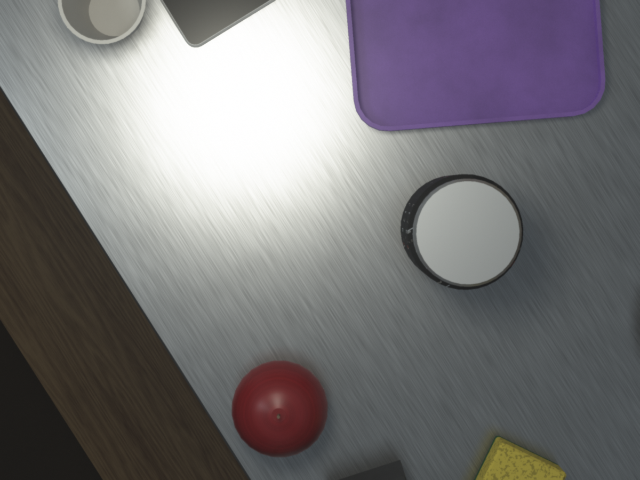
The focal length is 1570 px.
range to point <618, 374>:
1.319 m
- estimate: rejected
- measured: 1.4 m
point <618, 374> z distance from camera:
1.4 m
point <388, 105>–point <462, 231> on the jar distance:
0.179 m
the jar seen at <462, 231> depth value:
1.259 m
